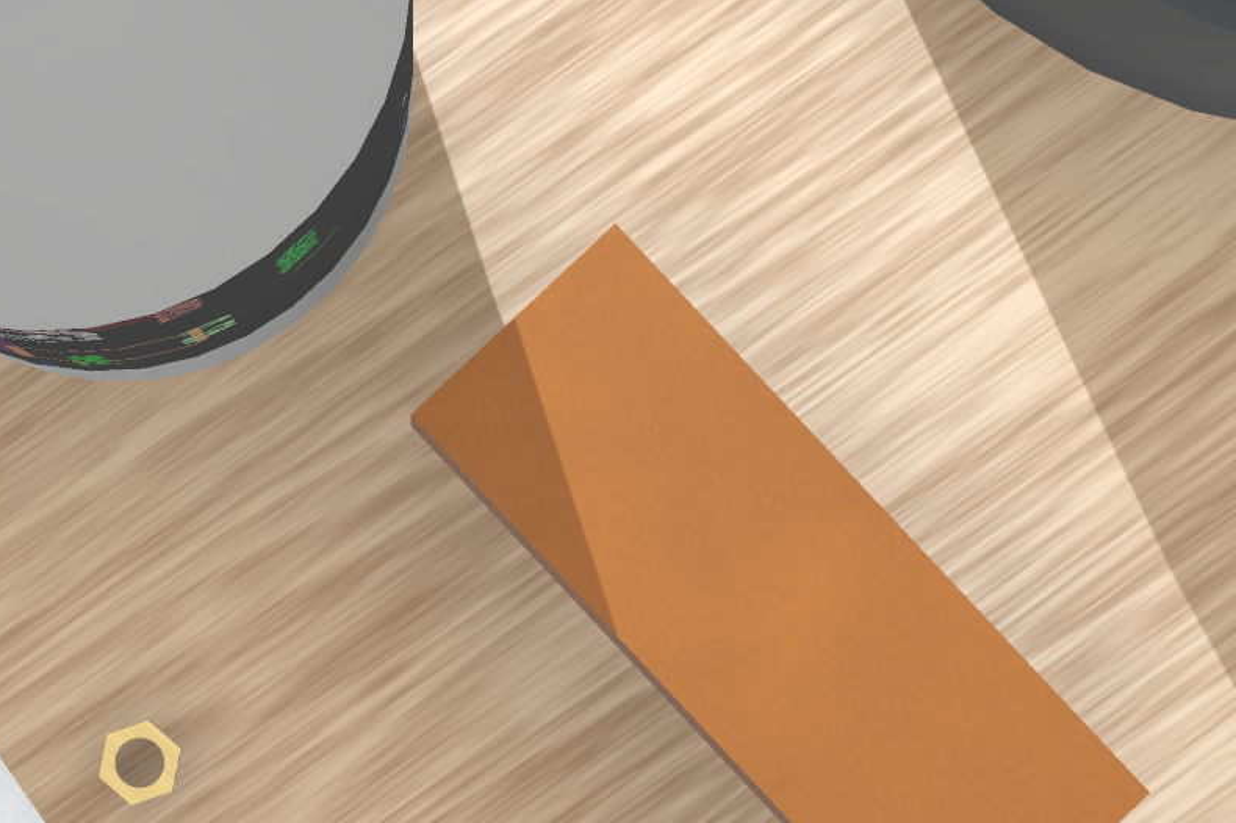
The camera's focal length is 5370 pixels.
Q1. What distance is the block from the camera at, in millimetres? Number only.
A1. 649

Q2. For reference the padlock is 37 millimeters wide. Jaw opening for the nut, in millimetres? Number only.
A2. 11

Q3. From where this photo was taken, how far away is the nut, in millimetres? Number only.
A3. 691

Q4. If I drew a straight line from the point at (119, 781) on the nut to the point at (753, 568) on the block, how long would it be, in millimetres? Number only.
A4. 94

